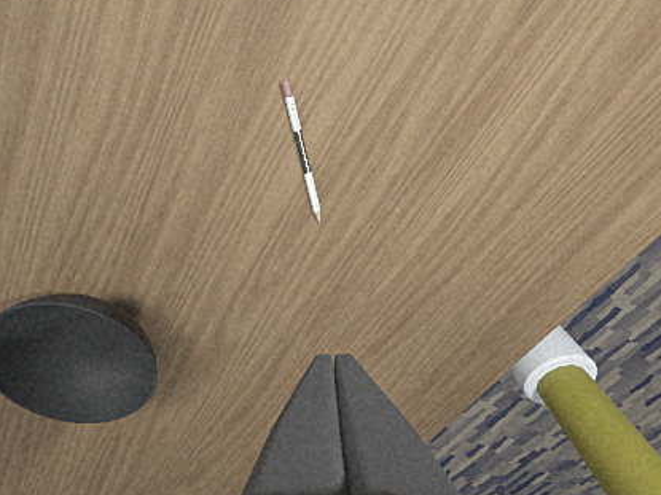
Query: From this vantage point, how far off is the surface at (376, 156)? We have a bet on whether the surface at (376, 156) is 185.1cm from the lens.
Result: 34.5cm.
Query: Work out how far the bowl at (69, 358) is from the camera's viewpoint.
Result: 42cm.
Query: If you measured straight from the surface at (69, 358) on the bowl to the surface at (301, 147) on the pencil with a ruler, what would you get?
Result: 36.4cm.
